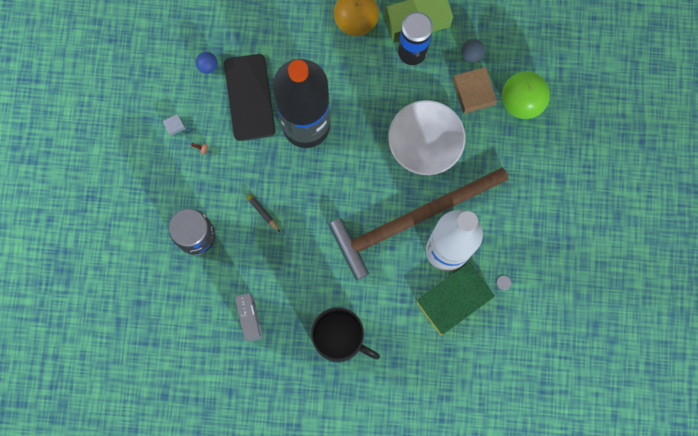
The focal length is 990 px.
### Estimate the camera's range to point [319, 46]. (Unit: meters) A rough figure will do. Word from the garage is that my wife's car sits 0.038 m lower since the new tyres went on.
1.8 m

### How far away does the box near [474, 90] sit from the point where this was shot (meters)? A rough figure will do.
1.8 m

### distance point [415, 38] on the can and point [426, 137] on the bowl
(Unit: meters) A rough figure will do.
0.2 m

